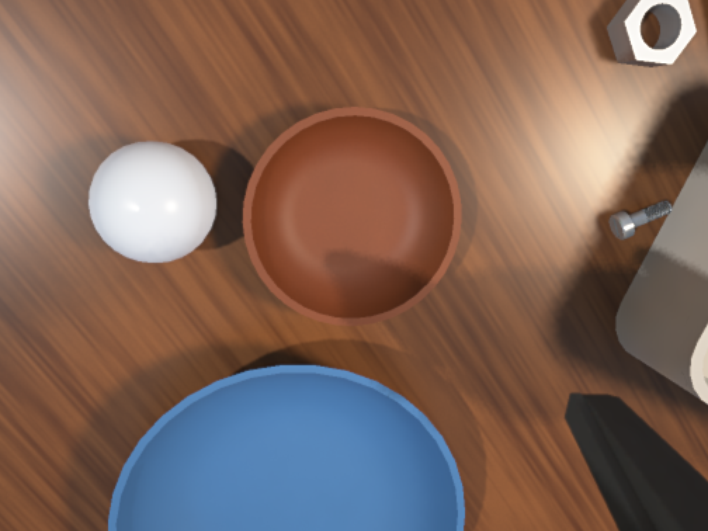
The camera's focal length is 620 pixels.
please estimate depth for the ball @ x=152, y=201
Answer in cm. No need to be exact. Approx. 20 centimeters.
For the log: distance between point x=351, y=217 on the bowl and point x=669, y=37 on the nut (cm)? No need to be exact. Approx. 14 centimeters.
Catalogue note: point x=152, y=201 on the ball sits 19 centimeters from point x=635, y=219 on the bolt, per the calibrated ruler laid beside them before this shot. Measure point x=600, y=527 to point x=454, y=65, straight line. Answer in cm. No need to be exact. Approx. 23 centimeters.
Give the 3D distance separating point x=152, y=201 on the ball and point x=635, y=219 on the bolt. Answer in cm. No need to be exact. 19 centimeters.
